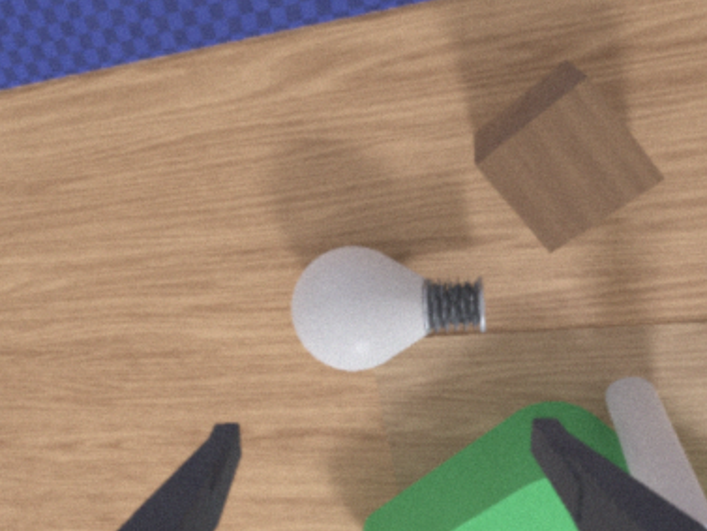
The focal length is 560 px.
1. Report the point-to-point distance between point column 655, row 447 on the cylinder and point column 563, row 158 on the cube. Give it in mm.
135
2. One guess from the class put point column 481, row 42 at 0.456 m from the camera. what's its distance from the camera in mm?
228
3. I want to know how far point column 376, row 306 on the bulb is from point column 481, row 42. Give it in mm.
116
